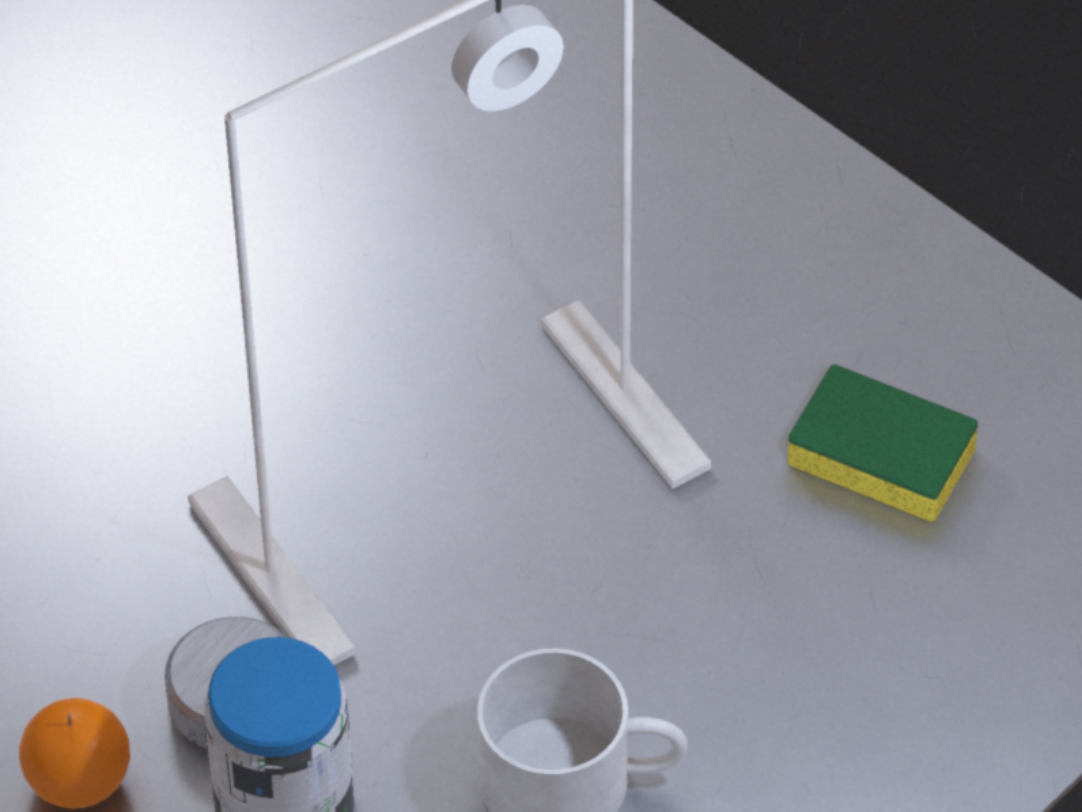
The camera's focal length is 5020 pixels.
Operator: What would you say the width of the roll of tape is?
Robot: 0.2 ft
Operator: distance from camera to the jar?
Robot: 9.8 ft
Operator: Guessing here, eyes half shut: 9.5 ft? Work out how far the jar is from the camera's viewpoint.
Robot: 9.8 ft
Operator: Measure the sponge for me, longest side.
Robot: 0.4 ft
